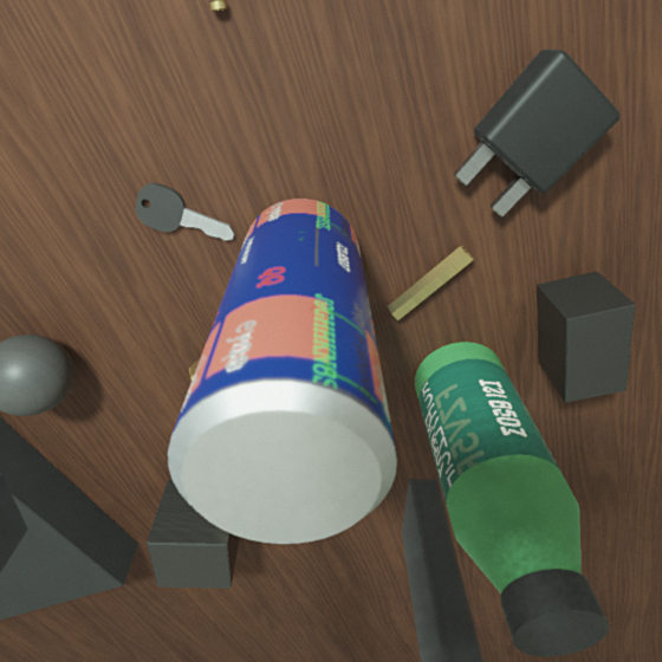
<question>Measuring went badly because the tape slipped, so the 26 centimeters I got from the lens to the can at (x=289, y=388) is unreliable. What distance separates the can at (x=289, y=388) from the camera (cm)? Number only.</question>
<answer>9.5</answer>
